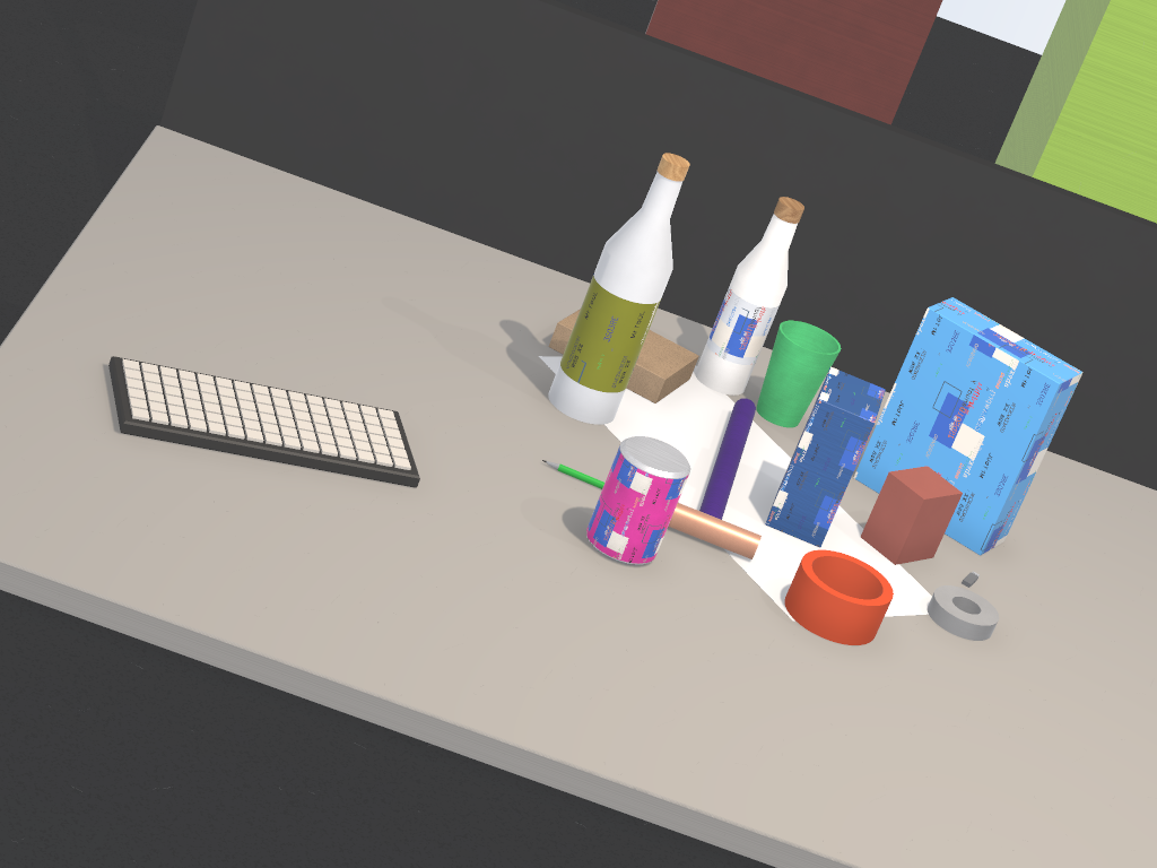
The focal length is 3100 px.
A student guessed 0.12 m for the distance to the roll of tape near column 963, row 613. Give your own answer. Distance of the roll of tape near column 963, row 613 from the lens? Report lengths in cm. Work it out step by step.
Real size ≈ 7.0 cm
Opposite edges: (932, 597), (994, 628)
Size in pixels = √((994 − 932)² + (628 − 597)²) = 69 px
Depth = focal length × real size / size in pixels = 3100 × 7.0 / 69 = 314.5 cm
